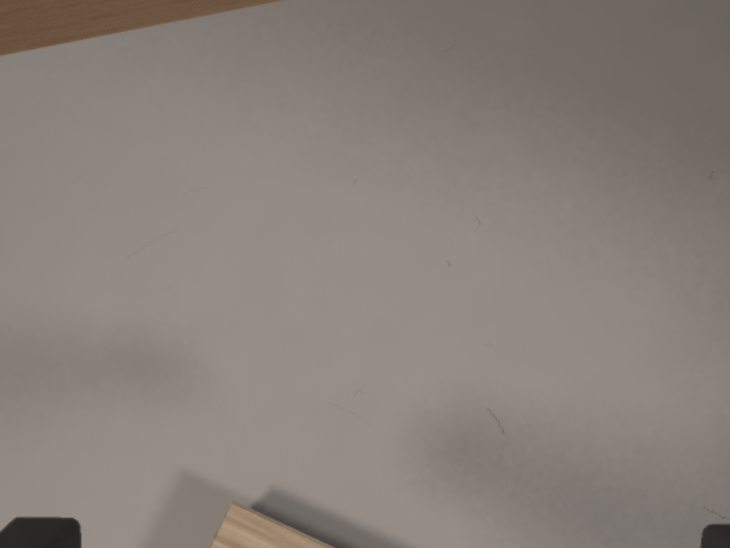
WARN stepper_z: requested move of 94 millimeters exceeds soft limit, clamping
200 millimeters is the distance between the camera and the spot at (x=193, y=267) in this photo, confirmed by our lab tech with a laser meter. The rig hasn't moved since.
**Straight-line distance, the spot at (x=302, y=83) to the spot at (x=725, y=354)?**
It comes to 189 millimeters.

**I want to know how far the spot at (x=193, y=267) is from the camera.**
I'll go with the given 200 millimeters.

